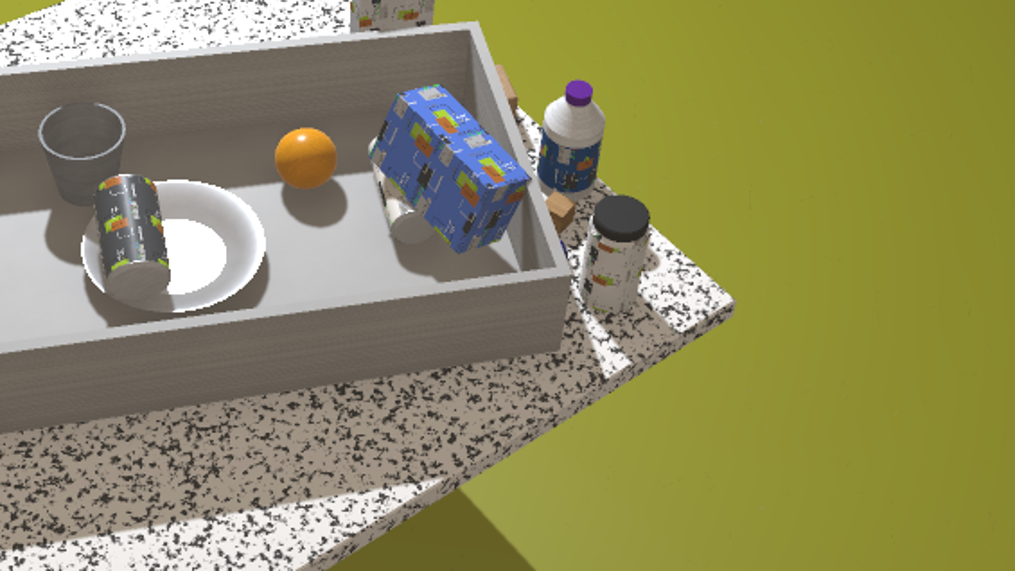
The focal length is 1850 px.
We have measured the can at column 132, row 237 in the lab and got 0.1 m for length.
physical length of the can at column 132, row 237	0.1 m
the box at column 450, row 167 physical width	0.08 m
